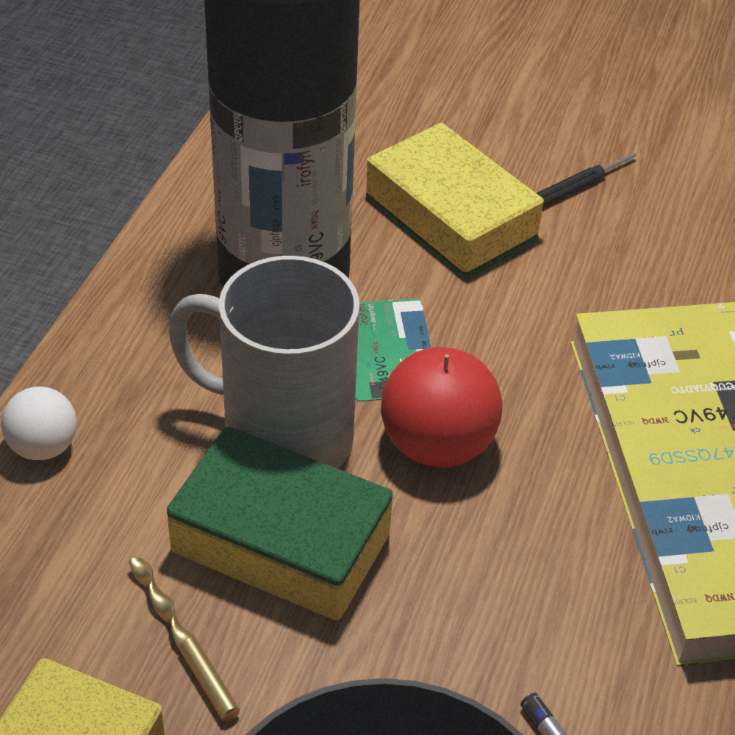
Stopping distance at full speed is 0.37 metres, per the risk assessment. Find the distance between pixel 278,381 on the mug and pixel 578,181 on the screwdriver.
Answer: 0.349 metres.
